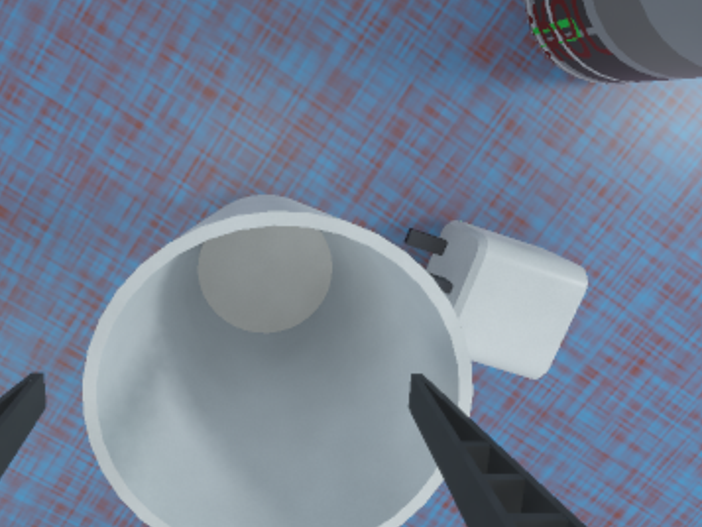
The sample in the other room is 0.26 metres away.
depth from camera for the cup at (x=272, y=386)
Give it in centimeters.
19.8 centimetres

